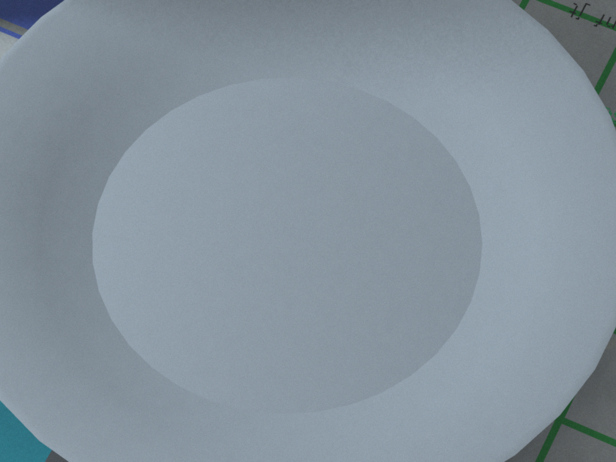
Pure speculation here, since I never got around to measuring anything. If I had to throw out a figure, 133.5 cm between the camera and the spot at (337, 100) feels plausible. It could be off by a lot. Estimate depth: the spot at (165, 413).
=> 72.7 cm.
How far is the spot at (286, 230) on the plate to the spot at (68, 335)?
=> 8.3 cm.
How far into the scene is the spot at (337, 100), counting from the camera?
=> 79.4 cm.
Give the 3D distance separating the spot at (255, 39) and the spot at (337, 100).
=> 3.7 cm.
